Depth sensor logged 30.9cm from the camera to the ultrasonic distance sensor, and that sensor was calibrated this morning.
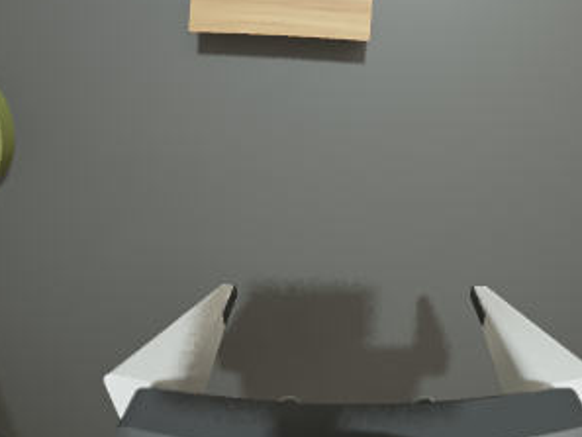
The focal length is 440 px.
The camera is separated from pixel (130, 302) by 35.3cm.
